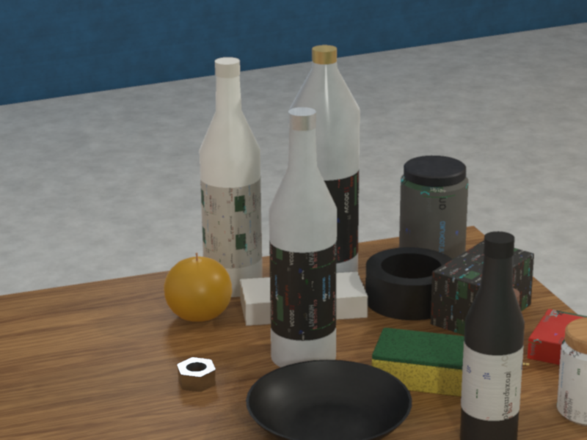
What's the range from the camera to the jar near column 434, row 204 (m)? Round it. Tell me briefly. Roughly 1.8 metres from the viewpoint.
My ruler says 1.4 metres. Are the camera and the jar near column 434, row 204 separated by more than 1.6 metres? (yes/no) no
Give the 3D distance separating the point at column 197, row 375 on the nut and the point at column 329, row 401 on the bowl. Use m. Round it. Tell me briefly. Straight line: 0.1 metres.
